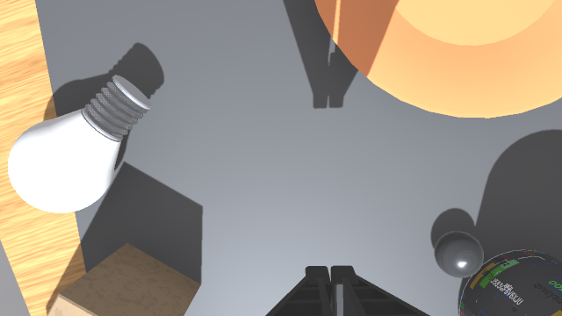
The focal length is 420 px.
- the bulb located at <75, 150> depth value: 20.9 centimeters
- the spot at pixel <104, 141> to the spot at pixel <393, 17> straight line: 17.3 centimeters
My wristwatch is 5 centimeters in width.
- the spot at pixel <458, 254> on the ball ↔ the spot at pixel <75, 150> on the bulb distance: 20.9 centimeters
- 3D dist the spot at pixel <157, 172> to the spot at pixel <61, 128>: 6.1 centimeters
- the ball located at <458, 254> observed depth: 22.8 centimeters
